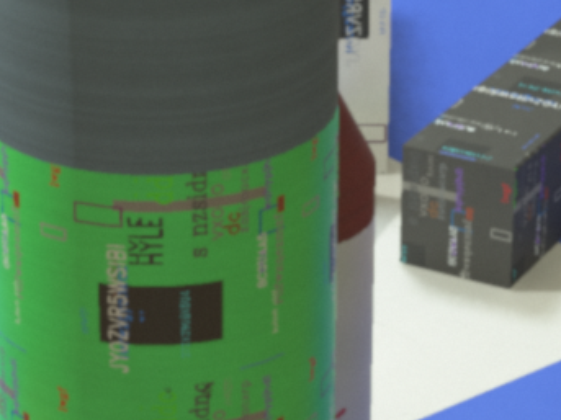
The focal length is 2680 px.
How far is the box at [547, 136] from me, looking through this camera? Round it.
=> 90 cm
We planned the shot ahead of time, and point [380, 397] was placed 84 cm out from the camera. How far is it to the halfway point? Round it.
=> 42 cm
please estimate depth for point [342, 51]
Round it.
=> 97 cm
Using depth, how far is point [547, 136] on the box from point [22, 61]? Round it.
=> 33 cm
